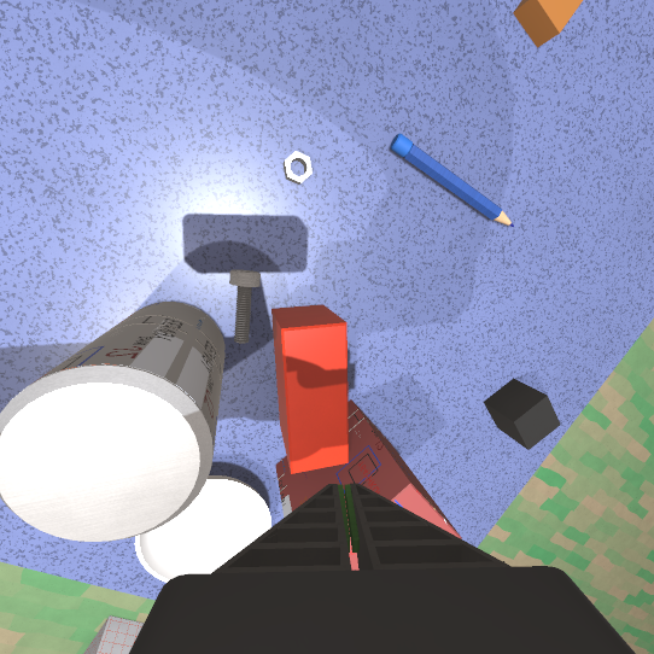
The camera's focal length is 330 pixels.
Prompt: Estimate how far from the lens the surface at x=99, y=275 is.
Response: I'd say 19.8 cm.

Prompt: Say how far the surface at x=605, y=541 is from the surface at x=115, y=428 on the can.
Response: Close to 237.3 cm.

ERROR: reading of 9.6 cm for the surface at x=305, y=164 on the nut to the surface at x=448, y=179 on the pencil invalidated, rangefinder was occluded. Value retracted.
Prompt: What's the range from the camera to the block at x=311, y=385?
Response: Estimated at 18.8 cm.

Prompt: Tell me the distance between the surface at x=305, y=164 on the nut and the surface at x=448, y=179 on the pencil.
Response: About 9.9 cm apart.

